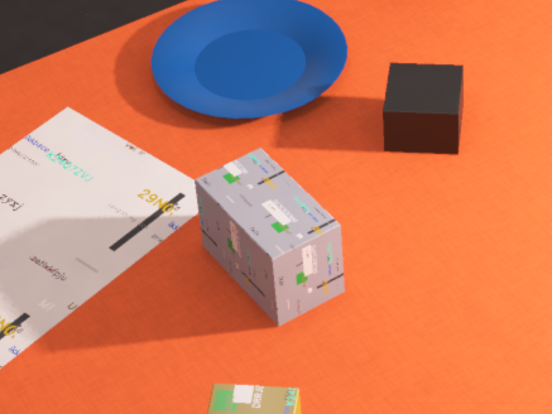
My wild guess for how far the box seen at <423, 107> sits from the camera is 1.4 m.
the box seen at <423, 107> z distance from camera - 1.75 m
